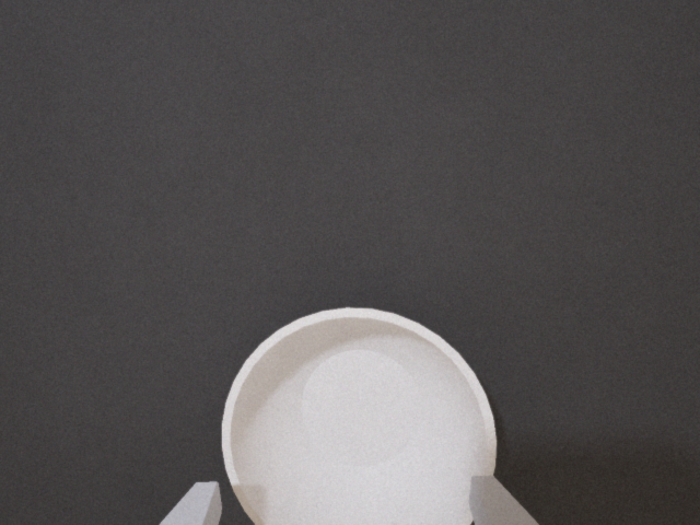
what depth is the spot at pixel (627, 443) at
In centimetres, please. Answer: 17.1 centimetres.
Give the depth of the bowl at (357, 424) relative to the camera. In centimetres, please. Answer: 17.6 centimetres.
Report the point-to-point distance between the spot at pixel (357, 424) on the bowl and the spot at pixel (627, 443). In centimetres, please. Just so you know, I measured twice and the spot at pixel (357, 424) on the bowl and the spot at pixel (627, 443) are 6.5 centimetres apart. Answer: 6.5 centimetres.
